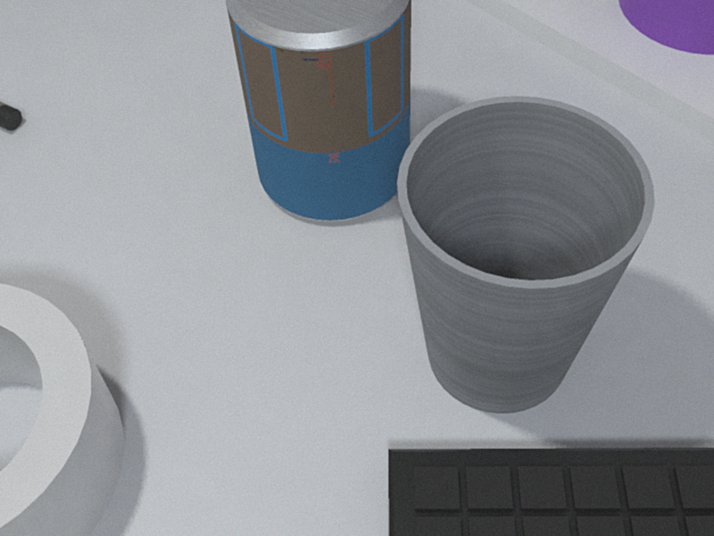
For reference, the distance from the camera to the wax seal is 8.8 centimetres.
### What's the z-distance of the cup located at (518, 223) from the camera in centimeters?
The camera is 36.6 centimetres from the cup located at (518, 223).

